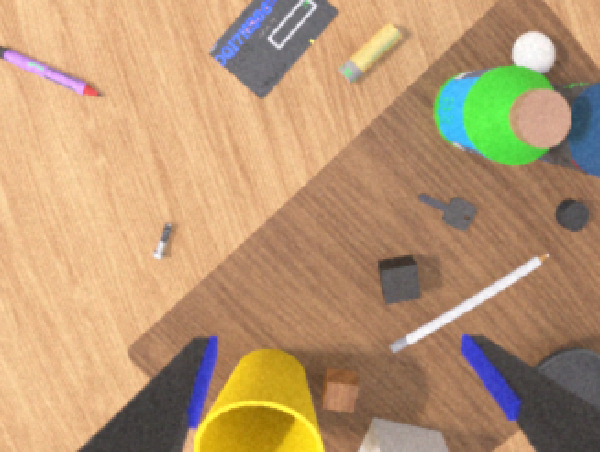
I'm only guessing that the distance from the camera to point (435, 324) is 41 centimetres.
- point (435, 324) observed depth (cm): 43
